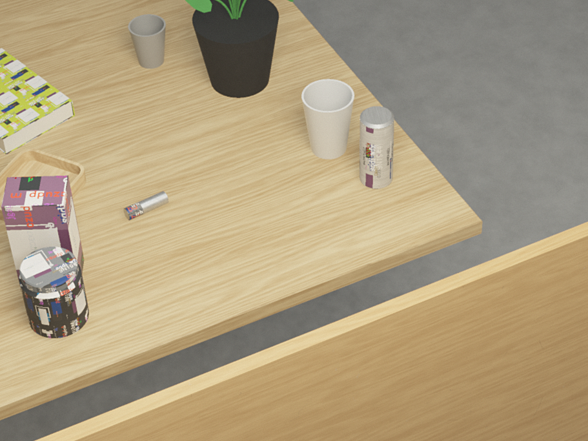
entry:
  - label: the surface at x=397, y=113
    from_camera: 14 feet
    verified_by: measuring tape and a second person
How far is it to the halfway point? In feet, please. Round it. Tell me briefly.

It works out to 7 feet.

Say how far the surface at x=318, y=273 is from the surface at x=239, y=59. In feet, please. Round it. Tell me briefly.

I get 2 feet.

